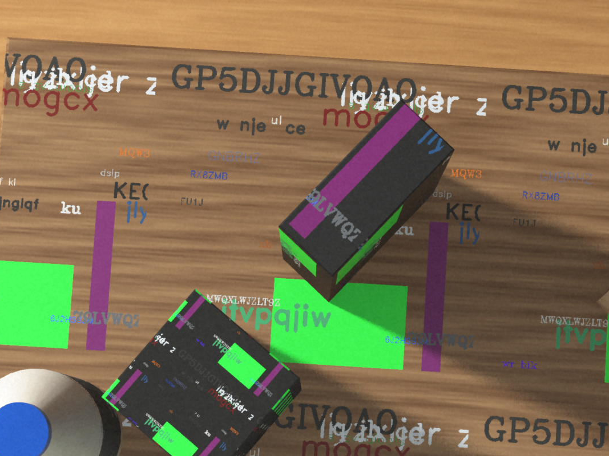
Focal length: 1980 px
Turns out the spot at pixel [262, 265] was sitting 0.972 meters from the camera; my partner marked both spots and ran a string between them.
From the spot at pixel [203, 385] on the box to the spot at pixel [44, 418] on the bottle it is 0.067 meters.
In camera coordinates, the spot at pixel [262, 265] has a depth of 0.972 meters.
